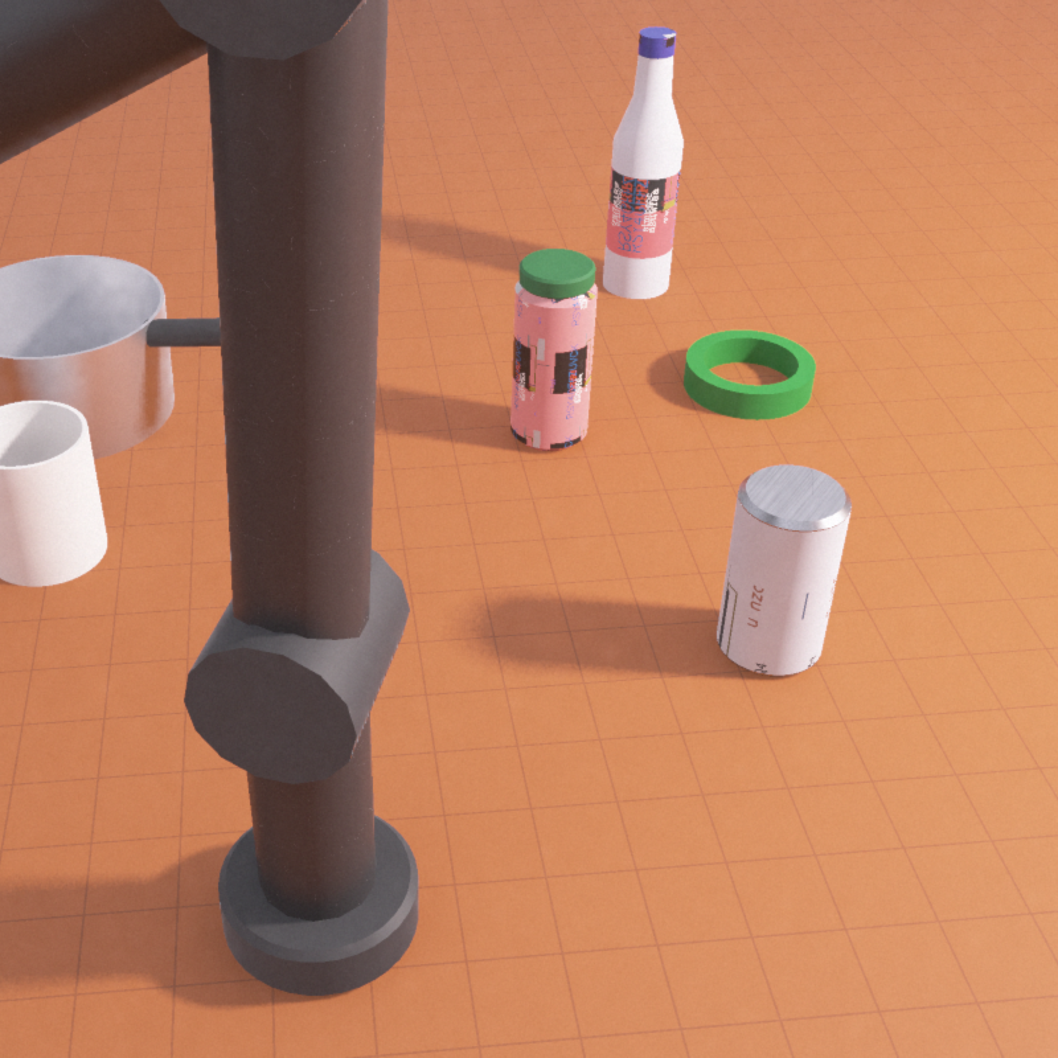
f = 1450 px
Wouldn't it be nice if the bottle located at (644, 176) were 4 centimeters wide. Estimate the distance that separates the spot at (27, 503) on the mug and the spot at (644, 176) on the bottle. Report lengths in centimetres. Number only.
61

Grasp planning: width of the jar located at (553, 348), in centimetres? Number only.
6

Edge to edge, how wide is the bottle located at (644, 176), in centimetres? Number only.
6

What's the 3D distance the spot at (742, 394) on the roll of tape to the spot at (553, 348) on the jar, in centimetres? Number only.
18

